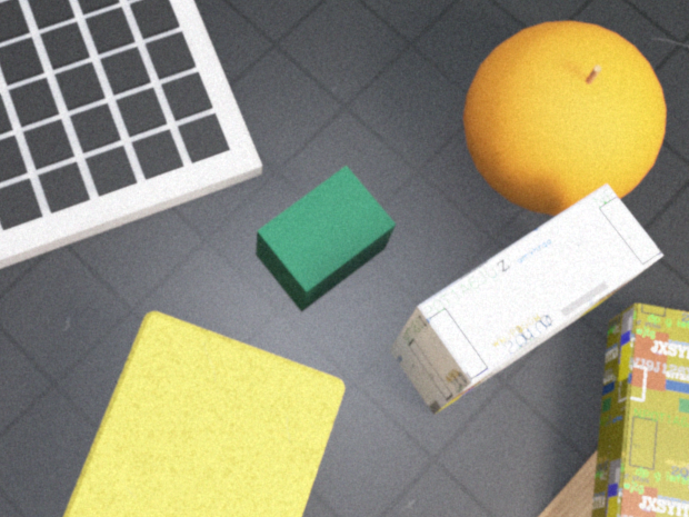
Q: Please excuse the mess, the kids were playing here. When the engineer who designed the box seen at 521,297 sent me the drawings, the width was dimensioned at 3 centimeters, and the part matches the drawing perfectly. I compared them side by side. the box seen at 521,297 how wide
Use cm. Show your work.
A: Actual size ≈ 3.0 cm (from the question)
No estimate is needed, so the answer is 3.0 cm.
